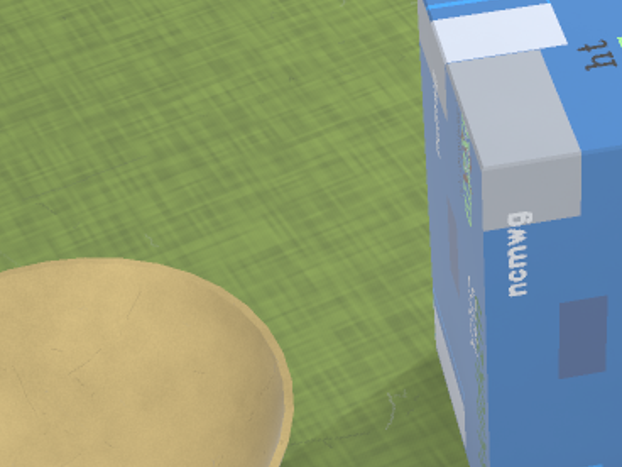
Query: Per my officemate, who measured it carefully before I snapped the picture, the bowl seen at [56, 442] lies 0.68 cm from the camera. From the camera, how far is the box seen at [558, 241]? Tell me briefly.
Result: Estimated at 0.542 m.
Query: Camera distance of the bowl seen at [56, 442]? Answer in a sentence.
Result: I think there's been a mix-up: it looks like 0.676 m, not 0.68 cm.
